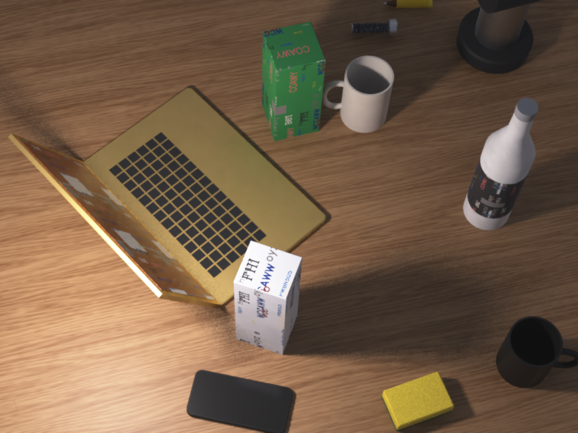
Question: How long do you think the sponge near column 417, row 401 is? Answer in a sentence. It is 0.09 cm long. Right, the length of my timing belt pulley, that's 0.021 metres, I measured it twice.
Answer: Roughly 0.09 metres. The 0.09 cm figure must have the wrong number or unit.

